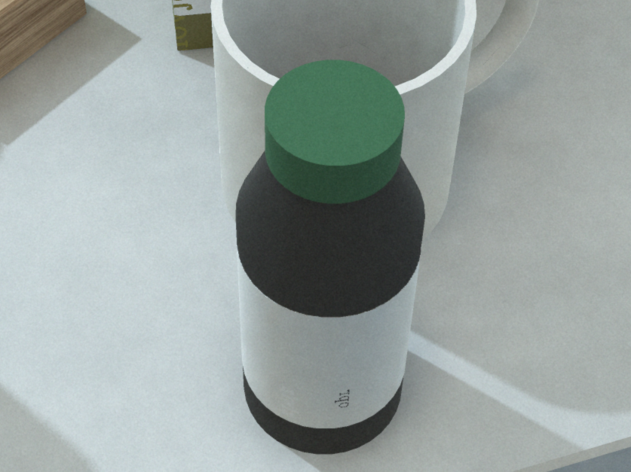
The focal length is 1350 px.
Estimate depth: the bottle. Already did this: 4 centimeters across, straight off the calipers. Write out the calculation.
Real size = 4.0 cm (from the question)
Endpoints: (237, 246), (418, 268)
Size in pixels = sqrt((418 - 237)^2 + (268 - 246)^2) = 182 px
Depth = focal length * real size / size in pixels = 1350 * 4.0 / 182 = 29.7 cm
